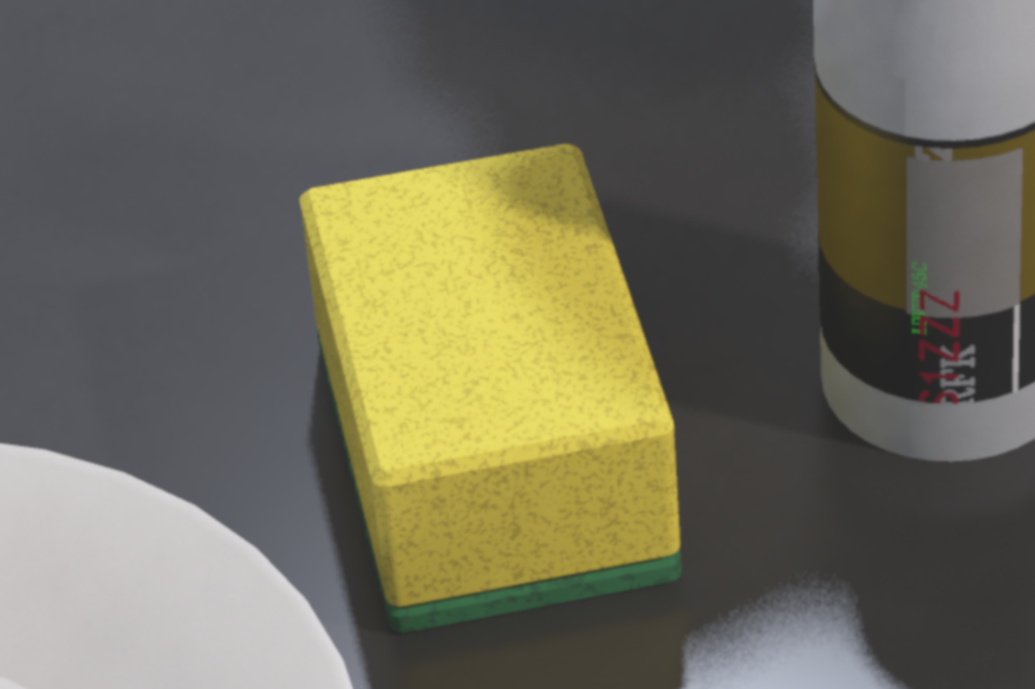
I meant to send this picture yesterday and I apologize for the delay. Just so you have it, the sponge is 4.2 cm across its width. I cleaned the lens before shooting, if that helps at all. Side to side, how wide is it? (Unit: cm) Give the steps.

Actual size = 4.2 cm (as stated)
Answer: 4.2 cm
